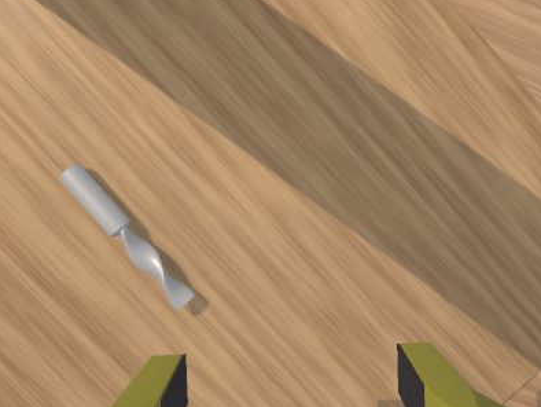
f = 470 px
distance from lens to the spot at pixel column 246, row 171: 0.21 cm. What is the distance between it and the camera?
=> It looks closer to 0.215 m, so I'd double-check that 0.21 cm.
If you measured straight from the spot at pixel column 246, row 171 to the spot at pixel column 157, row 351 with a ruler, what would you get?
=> ~0.094 m
